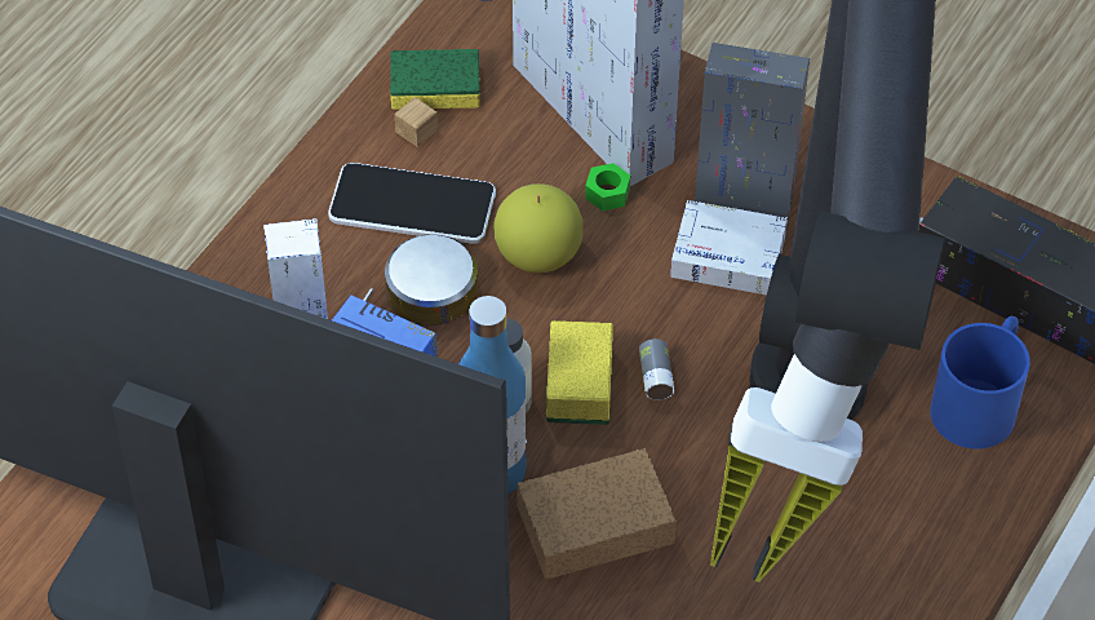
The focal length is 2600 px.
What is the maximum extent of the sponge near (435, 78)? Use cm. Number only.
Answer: 9
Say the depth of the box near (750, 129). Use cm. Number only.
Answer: 237
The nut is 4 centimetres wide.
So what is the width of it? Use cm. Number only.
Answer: 4
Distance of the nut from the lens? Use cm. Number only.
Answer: 246
